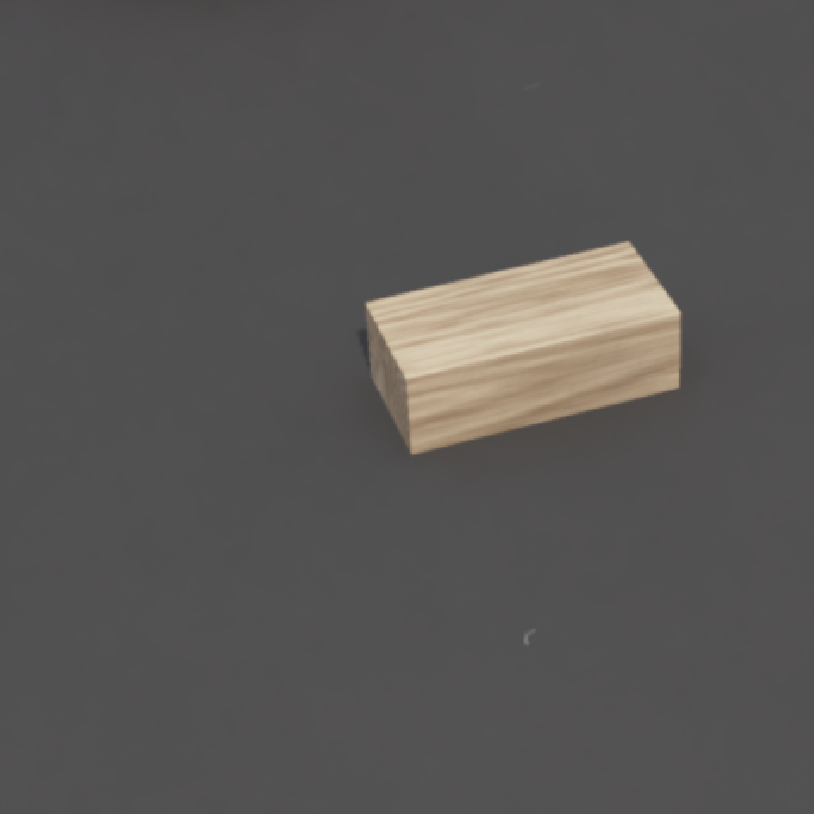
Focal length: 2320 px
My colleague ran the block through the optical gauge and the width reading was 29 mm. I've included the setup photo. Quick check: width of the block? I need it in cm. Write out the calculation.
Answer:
Actual size ~ 2.9 cm, as given
There's nothing to calculate: the width is 2.9 cm.
